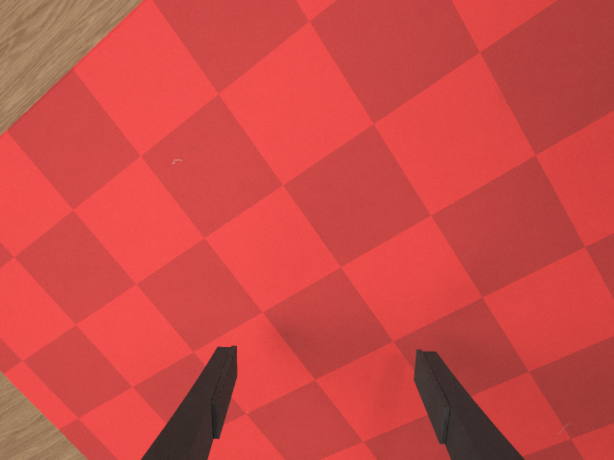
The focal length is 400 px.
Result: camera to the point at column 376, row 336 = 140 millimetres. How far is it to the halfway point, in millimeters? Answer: 70 millimetres
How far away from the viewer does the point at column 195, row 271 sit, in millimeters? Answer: ~140 millimetres
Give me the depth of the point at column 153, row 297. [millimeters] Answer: ~146 millimetres
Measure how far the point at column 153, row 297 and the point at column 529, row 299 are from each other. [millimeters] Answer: ~128 millimetres
